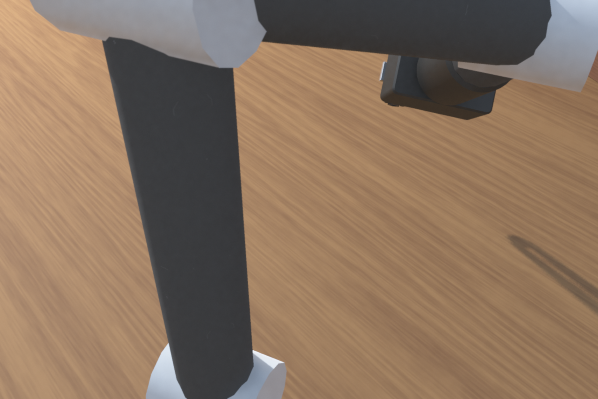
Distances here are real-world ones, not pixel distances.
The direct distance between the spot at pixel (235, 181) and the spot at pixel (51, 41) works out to 907 millimetres.
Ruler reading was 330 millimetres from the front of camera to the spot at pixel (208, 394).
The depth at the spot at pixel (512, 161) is 729 millimetres.
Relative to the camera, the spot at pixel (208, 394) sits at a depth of 330 millimetres.
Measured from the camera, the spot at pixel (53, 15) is 197 millimetres away.
